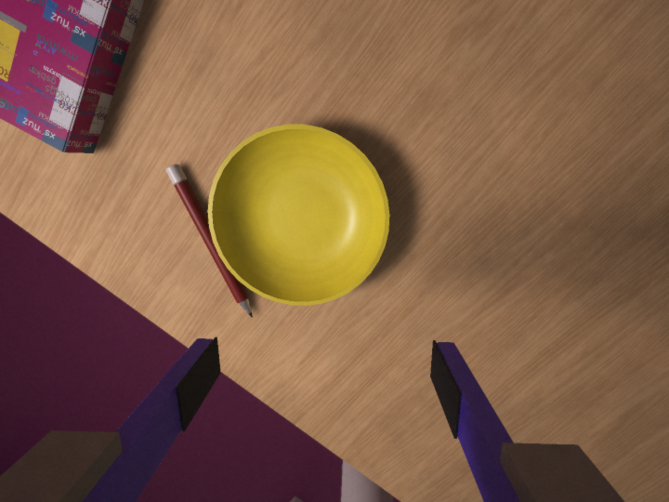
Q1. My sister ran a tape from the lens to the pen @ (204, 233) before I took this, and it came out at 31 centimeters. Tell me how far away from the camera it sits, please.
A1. That's 31 centimeters.

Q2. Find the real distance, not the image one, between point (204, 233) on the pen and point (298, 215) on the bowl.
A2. 8.8 centimeters

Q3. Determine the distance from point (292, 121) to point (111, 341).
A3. I get 166.9 centimeters.

